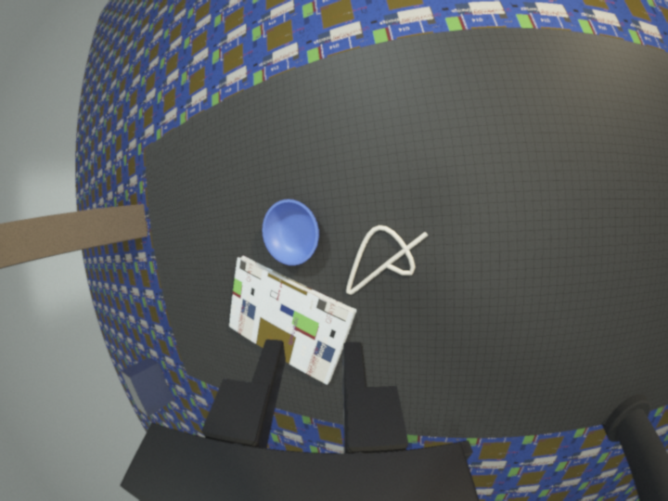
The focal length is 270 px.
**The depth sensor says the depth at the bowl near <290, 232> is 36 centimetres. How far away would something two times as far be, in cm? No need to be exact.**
72

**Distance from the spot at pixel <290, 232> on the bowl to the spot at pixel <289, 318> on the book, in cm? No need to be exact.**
12

